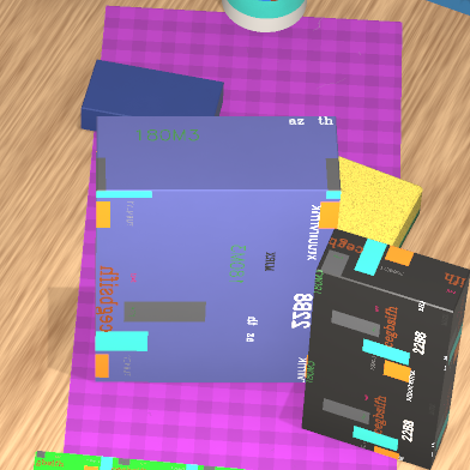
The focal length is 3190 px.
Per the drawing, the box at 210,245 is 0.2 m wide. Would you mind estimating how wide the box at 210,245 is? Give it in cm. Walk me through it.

Real size: about 20.0 cm (your figure)
There's nothing to calculate: the width is 20.0 cm.
